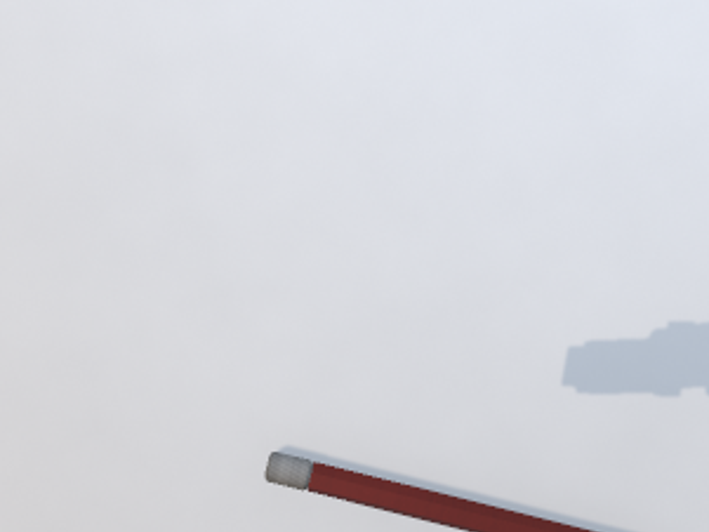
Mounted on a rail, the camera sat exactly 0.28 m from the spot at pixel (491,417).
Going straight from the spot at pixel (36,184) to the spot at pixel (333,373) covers 0.125 m.
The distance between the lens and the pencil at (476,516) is 0.27 m.
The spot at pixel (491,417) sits 0.28 m from the camera.
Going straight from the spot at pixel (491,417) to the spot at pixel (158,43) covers 0.174 m.
